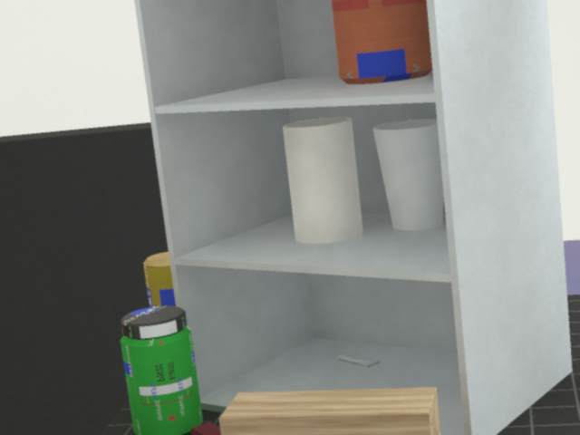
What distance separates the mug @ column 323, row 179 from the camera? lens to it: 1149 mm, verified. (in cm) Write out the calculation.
Distance ≈ 114.9 cm (your figure)
There's nothing to calculate: the depth is 114.9 cm.
